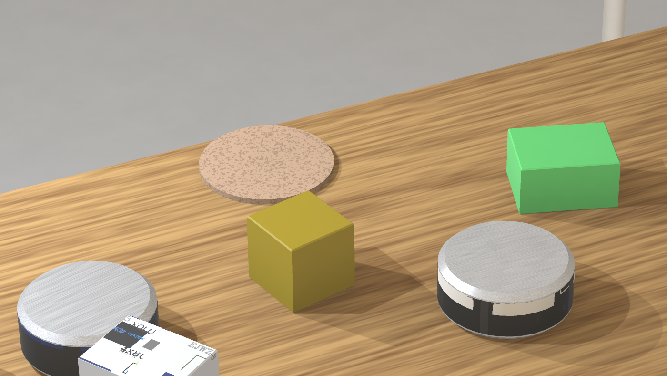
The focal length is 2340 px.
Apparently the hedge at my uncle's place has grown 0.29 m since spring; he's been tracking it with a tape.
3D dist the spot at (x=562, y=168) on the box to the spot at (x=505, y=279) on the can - 0.13 m
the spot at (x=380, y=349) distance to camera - 1.43 m
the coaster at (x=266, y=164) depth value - 1.6 m
